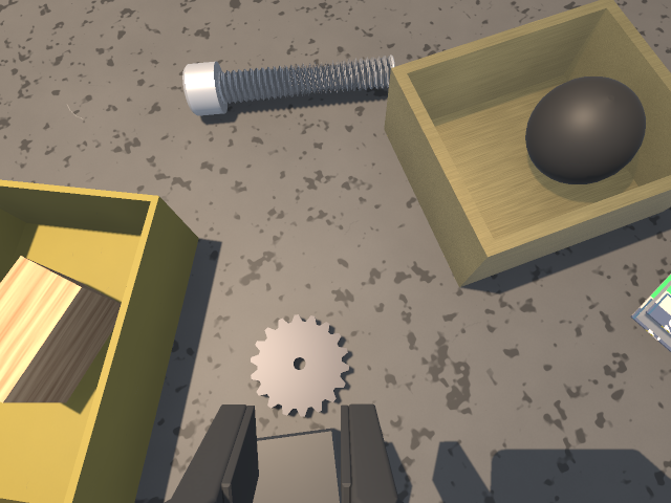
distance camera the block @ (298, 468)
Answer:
19.3 cm
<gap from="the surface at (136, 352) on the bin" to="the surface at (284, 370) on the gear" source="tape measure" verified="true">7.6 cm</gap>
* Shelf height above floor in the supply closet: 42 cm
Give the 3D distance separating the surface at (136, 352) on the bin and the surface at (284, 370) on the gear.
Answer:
7.6 cm
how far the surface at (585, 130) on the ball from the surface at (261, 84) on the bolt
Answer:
19.5 cm
